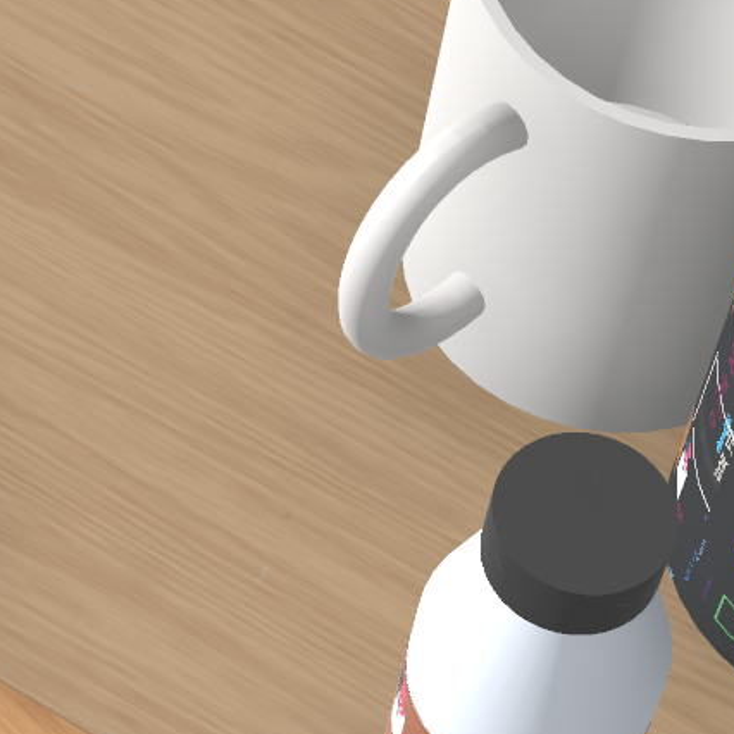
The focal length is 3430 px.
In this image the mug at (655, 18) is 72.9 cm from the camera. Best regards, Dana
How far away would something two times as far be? 145.8 cm
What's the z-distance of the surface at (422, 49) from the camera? approximately 76.1 cm
